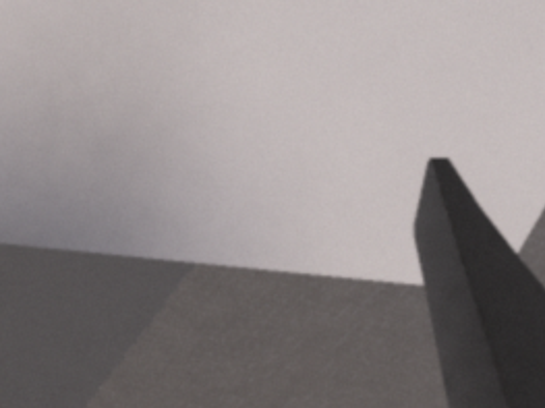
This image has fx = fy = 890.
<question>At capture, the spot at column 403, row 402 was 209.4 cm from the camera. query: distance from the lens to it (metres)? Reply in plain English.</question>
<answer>The stated value is 2.094 meters.</answer>
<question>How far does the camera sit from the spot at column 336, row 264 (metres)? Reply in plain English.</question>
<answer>The depth is 0.455 meters.</answer>
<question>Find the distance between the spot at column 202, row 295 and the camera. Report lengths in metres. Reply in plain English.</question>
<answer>1.772 meters from the camera.</answer>
